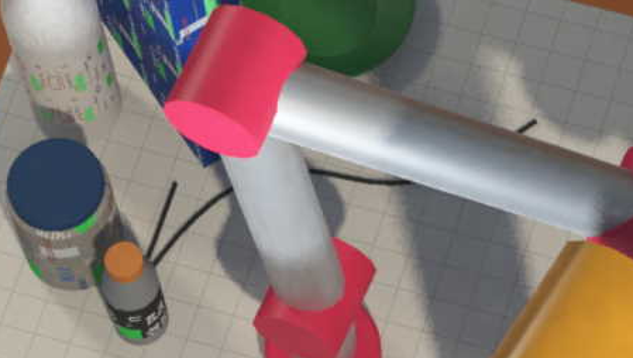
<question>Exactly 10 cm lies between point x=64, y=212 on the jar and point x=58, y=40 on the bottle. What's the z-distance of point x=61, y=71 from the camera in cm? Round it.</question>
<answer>187</answer>
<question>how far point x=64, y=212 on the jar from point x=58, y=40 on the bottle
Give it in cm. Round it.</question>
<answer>10</answer>
